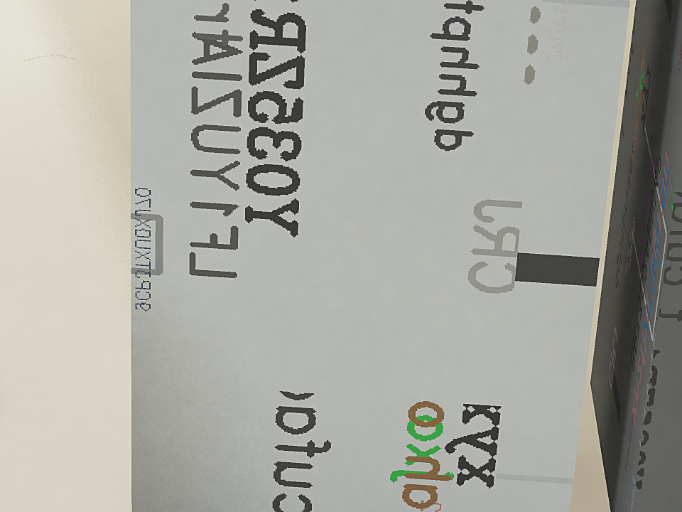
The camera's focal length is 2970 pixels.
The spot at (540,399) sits 24.5 in from the camera.
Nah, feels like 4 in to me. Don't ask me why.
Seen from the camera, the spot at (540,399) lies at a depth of 24.5 in.
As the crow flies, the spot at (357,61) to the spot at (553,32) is 1.5 in.
